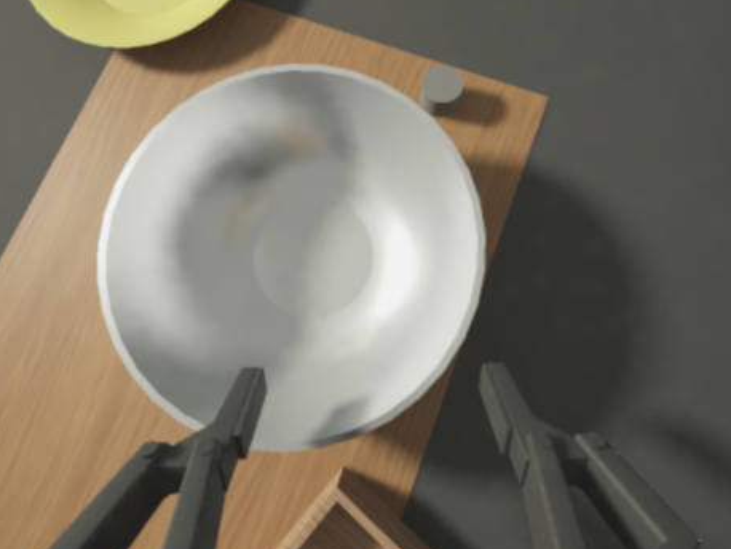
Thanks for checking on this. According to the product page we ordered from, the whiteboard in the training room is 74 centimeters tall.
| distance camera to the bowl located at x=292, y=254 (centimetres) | 19.9 |
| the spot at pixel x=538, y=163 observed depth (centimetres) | 19.6 |
